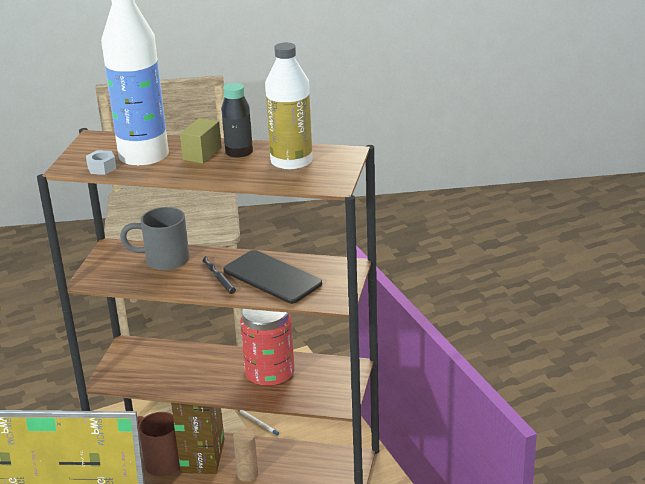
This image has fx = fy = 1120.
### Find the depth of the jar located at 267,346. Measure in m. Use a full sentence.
In camera coordinates, the jar located at 267,346 has a depth of 1.81 metres.

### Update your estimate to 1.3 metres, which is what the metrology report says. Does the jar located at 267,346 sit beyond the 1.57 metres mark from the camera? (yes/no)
no

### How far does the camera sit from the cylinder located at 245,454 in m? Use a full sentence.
The range from the camera to the cylinder located at 245,454 is 1.38 metres.

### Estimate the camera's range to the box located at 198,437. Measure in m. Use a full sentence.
The camera sees the box located at 198,437 at a depth of 1.39 metres.

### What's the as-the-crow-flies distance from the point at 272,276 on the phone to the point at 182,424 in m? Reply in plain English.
Straight-line distance, the point at 272,276 on the phone to the point at 182,424: 0.25 metres.

